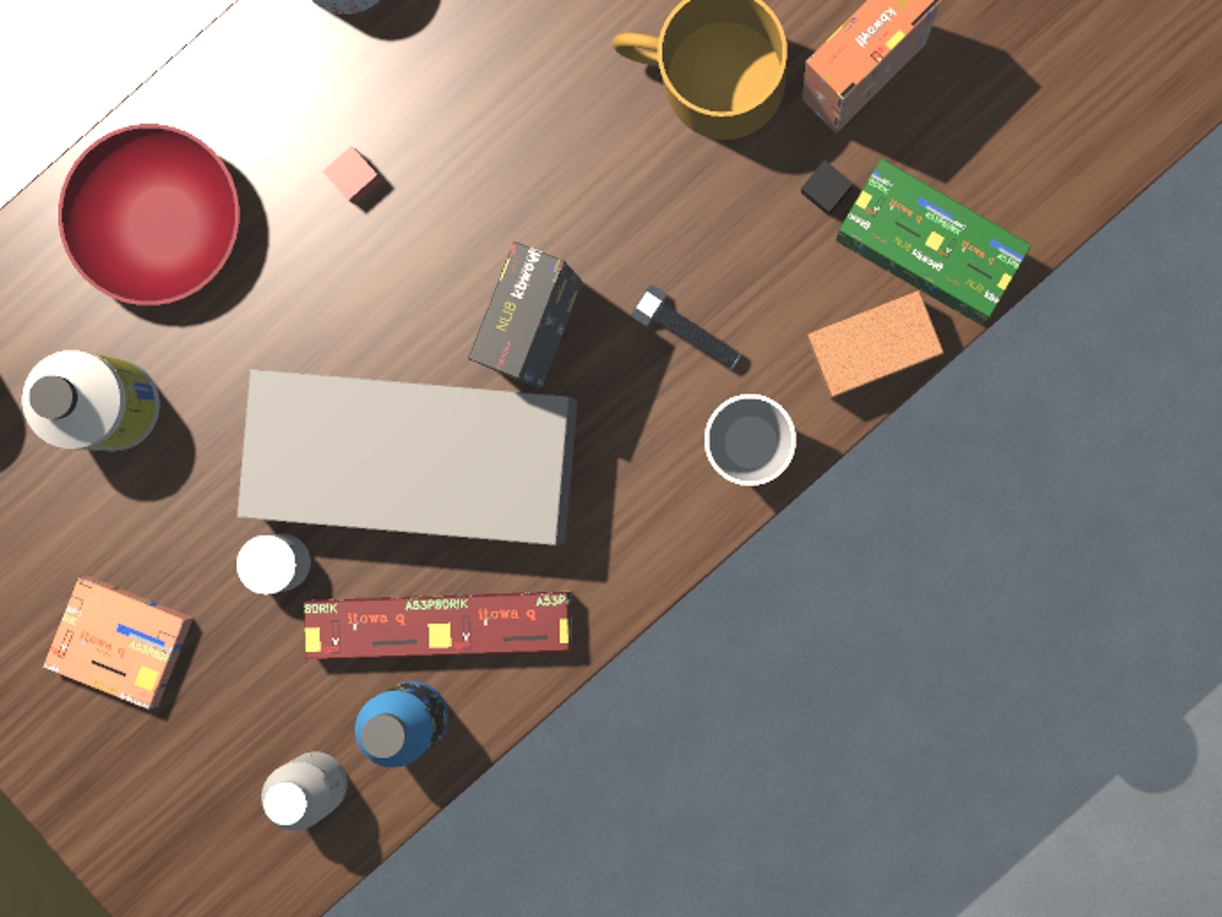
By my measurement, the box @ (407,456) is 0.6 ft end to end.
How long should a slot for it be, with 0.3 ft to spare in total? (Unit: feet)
0.9 ft.
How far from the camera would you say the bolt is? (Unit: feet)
Around 4.5 ft.
